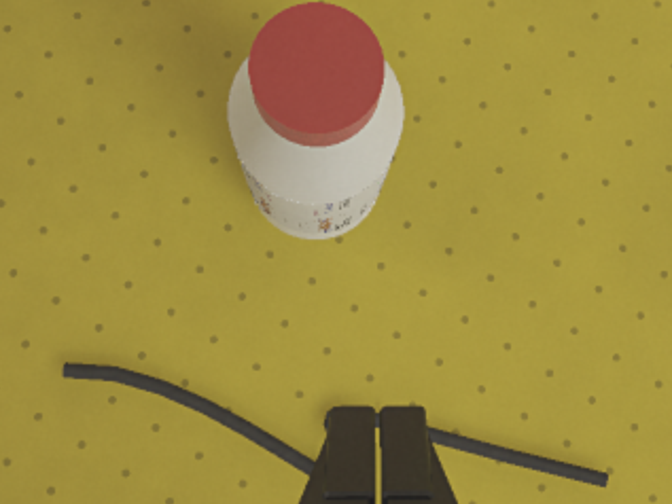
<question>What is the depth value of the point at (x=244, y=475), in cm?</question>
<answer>31.5 cm</answer>
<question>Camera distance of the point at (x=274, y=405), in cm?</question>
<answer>31.8 cm</answer>
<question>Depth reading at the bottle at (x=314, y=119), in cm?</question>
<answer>20.9 cm</answer>
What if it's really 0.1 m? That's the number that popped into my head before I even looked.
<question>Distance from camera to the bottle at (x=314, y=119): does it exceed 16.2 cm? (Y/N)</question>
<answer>Y</answer>
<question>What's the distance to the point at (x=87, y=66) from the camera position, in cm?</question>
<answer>33 cm</answer>
